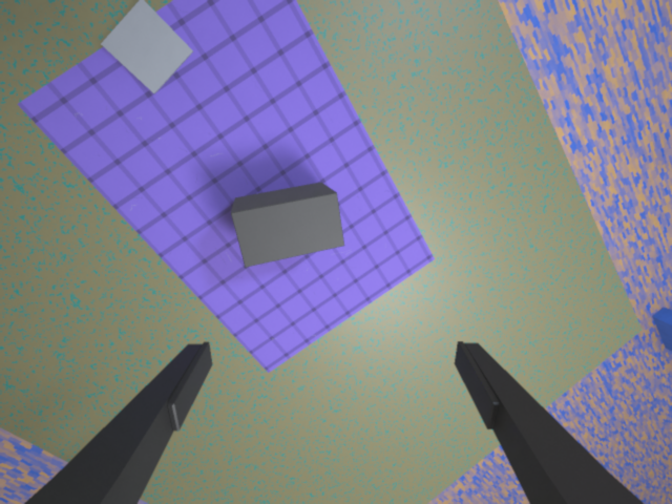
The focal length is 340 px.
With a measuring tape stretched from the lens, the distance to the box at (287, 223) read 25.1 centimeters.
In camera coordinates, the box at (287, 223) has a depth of 25.1 centimeters.
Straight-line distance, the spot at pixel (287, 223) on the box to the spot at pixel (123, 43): 17.5 centimeters.
